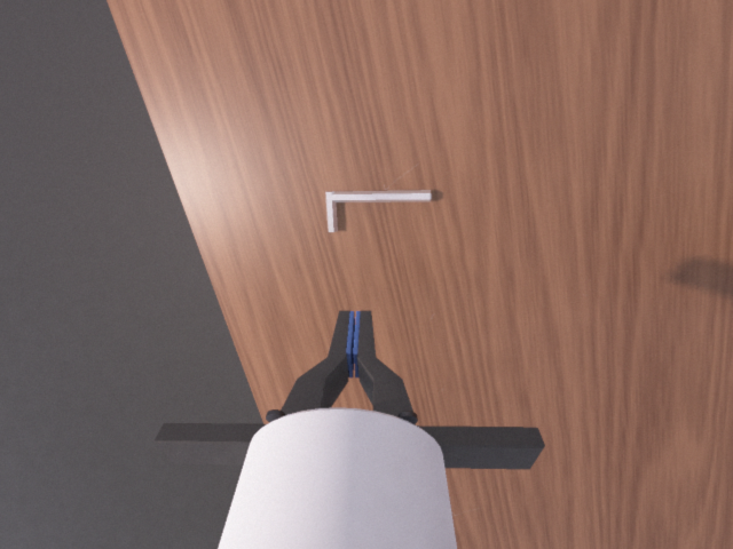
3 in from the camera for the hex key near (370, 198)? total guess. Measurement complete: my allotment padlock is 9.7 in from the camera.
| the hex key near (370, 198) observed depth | 10 in |
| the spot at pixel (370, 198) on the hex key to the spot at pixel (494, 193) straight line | 4 in |
